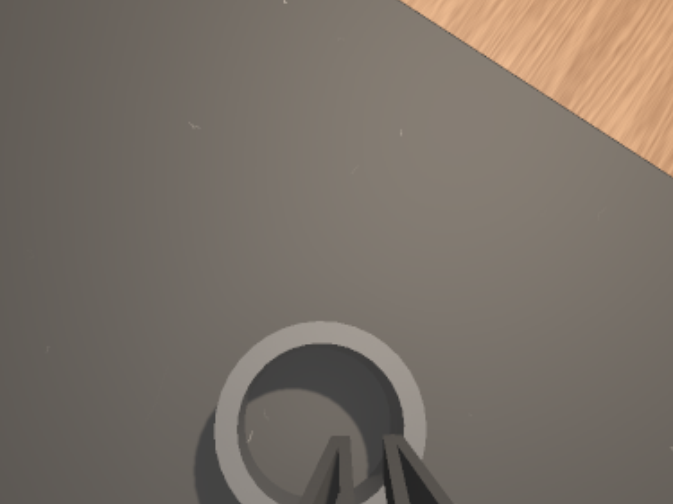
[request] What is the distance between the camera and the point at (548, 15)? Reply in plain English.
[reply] Roughly 109.8 cm.
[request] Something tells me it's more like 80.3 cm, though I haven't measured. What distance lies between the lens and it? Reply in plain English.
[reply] 109.8 cm from the camera.
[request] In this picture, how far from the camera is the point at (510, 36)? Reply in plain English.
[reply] Roughly 108.8 cm.
